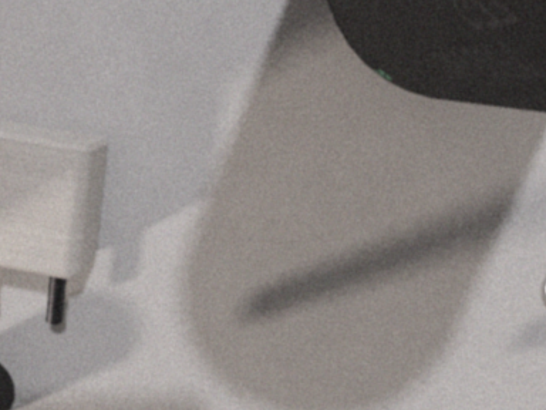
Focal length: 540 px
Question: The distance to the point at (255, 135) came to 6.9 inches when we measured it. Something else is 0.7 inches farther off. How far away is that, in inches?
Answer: 7.6

